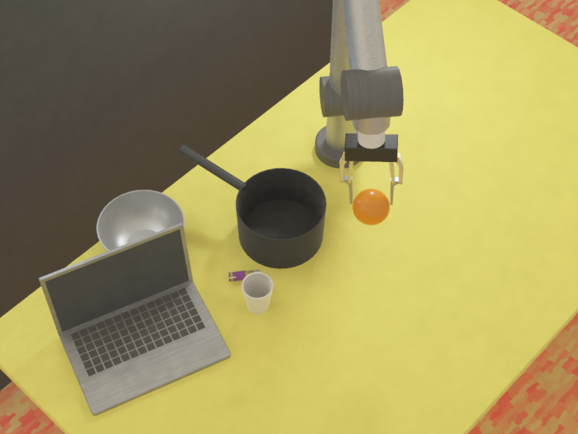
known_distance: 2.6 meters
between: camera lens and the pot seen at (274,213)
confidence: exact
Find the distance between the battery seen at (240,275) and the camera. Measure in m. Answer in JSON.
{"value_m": 2.47}
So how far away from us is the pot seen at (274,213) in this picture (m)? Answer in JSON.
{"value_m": 2.6}
